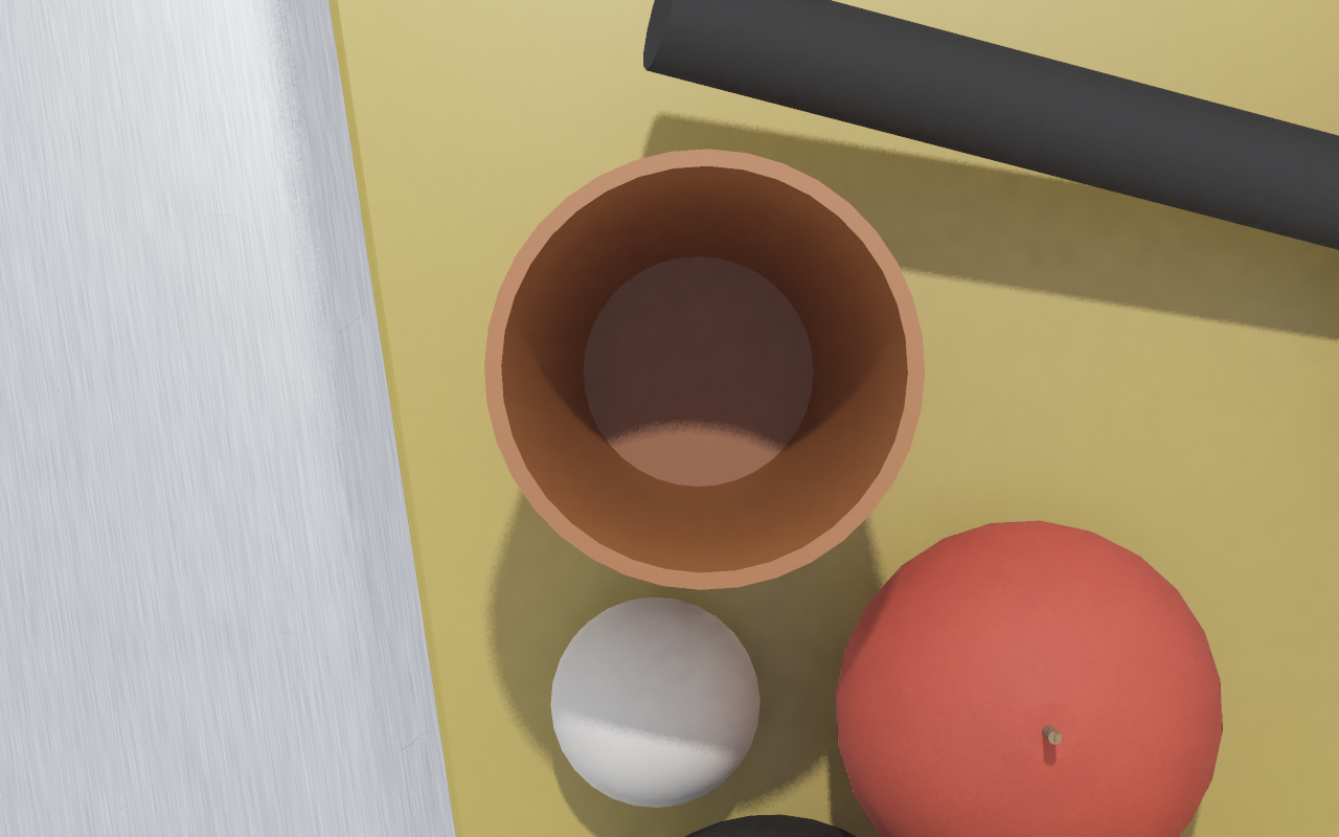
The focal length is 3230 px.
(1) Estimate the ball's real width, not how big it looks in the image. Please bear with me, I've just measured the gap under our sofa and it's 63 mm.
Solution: 42 mm
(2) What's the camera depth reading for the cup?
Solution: 678 mm
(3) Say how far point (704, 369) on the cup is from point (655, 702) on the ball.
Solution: 77 mm
